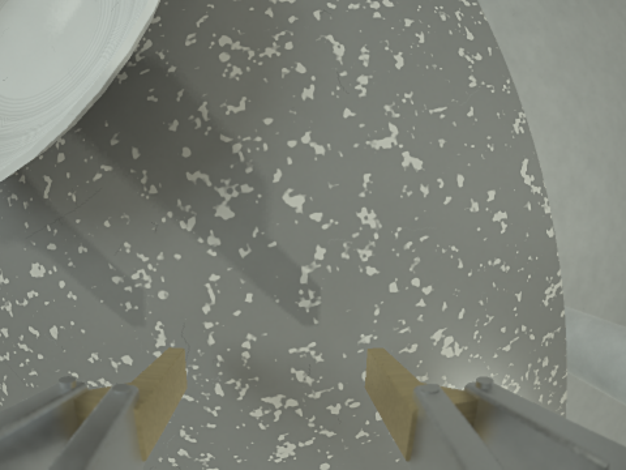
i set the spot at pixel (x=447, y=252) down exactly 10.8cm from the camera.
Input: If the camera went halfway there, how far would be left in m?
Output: Going by the figure you gave, it's 0.054m.
